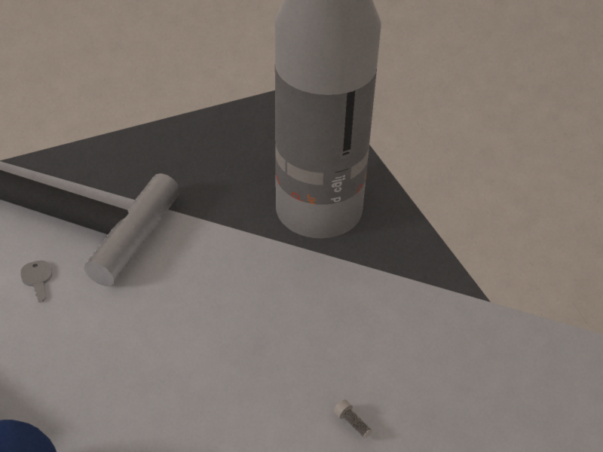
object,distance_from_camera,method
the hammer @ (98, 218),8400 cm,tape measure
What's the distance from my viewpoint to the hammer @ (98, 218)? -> About 68.7 cm, going by the photo. Is 8400 cm a typo?
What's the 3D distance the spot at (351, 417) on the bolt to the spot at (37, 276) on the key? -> It comes to 27.6 cm.
